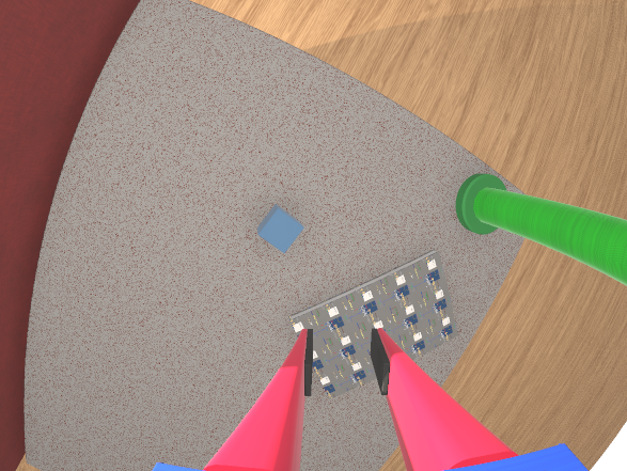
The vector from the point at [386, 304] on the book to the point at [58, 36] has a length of 519 mm.
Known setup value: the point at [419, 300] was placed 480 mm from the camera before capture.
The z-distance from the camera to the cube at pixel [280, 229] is 395 mm.
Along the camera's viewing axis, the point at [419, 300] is 480 mm out.
